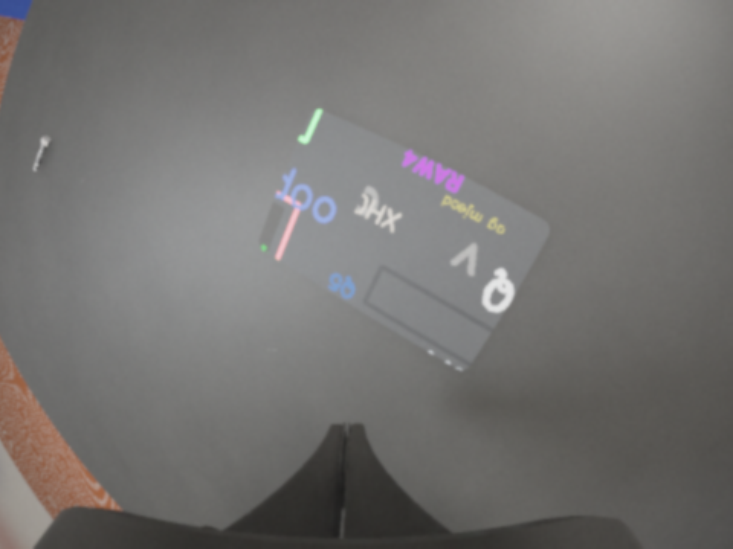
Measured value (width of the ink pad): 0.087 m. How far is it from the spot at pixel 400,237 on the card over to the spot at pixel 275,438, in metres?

approx 0.103 m

